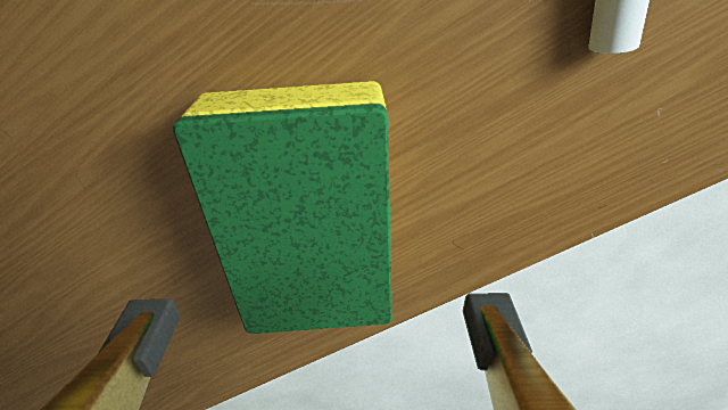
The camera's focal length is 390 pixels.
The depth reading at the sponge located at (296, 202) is 133 millimeters.
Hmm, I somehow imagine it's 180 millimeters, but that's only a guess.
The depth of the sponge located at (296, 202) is 133 millimeters.
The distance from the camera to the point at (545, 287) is 208 millimeters.
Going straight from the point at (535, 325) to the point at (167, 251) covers 202 millimeters.
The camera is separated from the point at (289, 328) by 171 millimeters.
